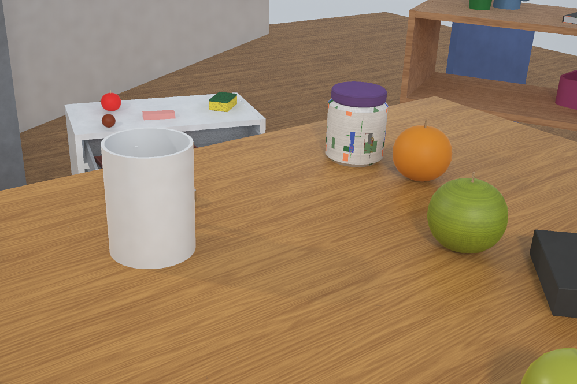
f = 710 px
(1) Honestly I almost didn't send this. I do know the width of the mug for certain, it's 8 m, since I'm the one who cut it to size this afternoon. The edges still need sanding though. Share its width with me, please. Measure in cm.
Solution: That 8 m doesn't fit this picture. I'd estimate 8 cm.
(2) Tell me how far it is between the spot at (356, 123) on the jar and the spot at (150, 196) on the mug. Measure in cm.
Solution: 33.8 cm
